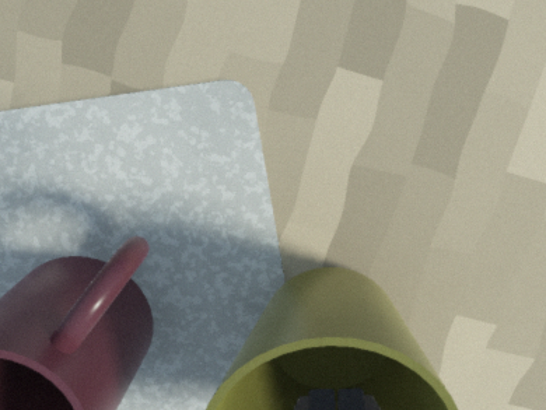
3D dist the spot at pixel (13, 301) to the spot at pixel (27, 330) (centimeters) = 3
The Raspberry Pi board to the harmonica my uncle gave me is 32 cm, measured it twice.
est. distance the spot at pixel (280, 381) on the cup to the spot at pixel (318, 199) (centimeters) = 9
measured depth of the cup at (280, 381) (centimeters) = 31
